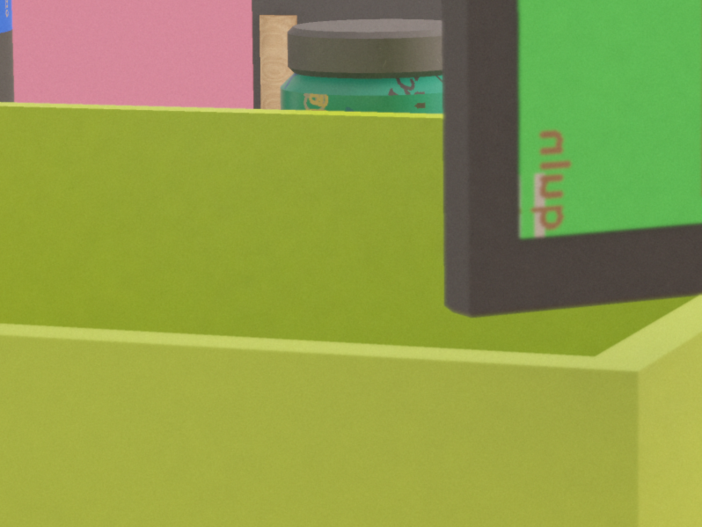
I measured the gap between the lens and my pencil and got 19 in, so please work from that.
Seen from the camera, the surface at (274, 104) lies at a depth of 90.3 in.
